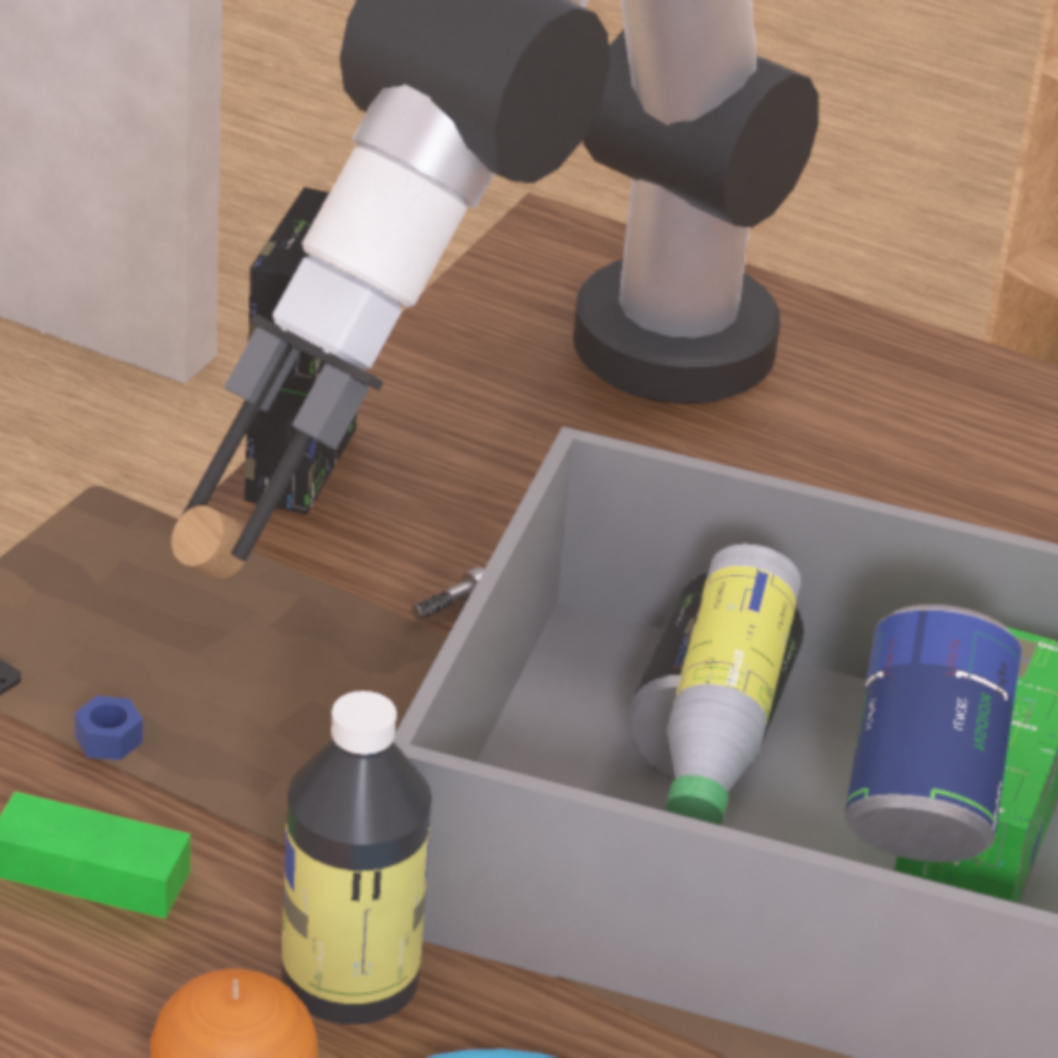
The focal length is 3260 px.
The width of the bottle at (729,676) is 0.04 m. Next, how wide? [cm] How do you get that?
True size ≈ 4.0 cm (your figure)
Answer: 4.0 cm
